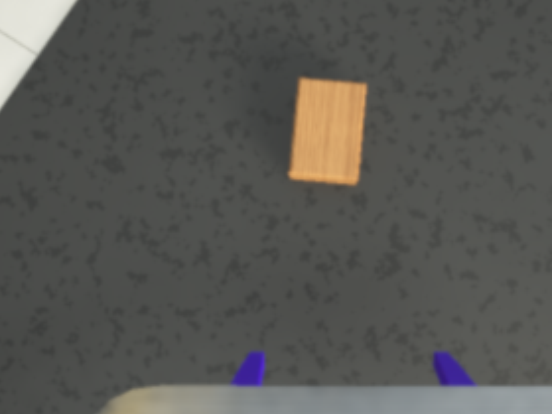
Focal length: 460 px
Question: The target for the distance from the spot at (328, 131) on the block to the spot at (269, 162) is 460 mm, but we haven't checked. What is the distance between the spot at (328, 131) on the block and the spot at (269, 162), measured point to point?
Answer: 40 mm

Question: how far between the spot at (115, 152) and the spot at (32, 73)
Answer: 66 mm

